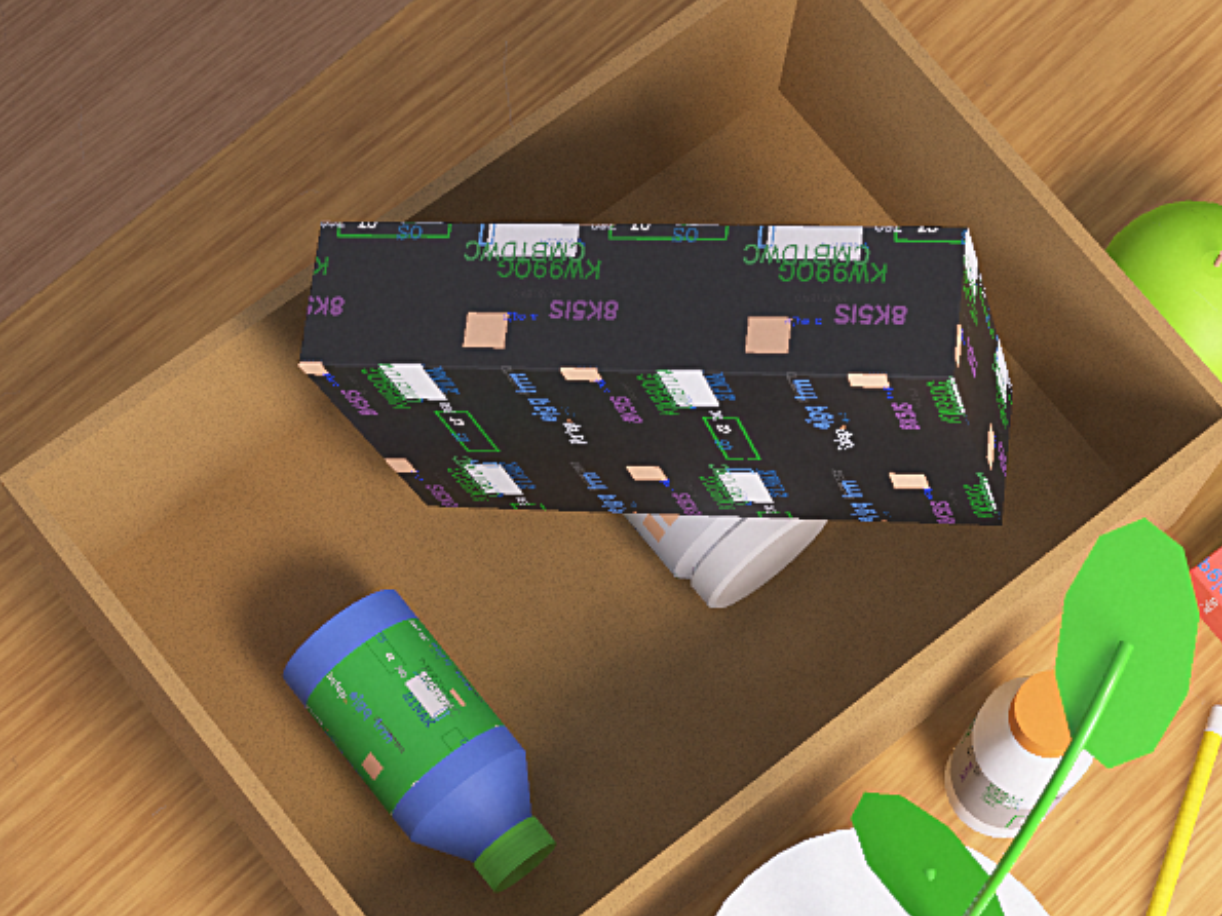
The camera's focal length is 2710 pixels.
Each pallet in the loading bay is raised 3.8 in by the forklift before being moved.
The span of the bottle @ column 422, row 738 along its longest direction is 4.7 in.
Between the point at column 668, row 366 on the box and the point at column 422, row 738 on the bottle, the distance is 7.7 in.
